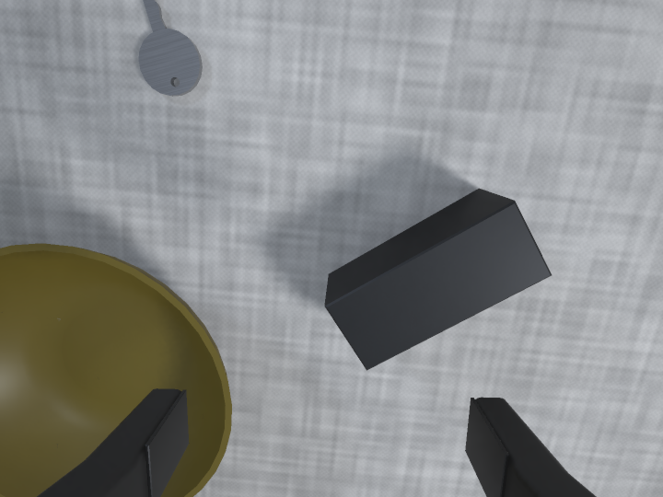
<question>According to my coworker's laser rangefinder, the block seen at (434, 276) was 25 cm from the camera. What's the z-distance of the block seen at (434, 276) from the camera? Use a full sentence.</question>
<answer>The camera sees the block seen at (434, 276) at a depth of 25 cm.</answer>
